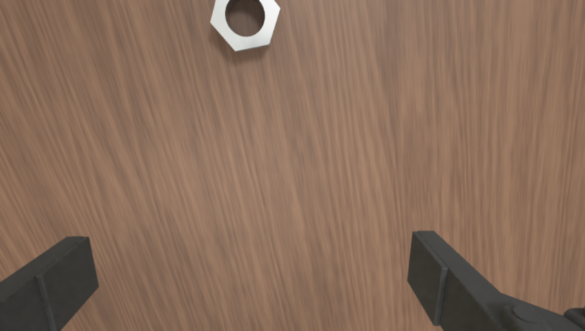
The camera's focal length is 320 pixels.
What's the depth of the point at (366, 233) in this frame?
It's about 22.8 cm away.

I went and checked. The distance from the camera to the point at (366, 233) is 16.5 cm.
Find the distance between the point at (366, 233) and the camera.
No need to estimate: it's 16.5 cm.

